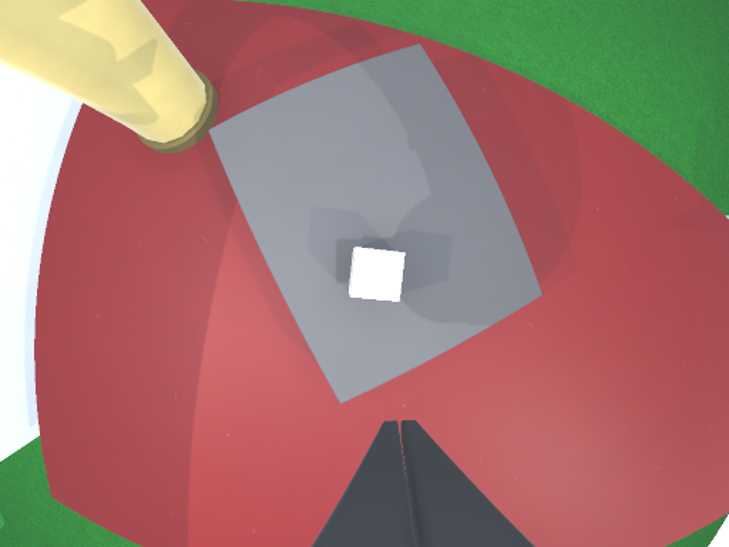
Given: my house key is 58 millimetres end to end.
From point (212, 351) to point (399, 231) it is 209 millimetres.
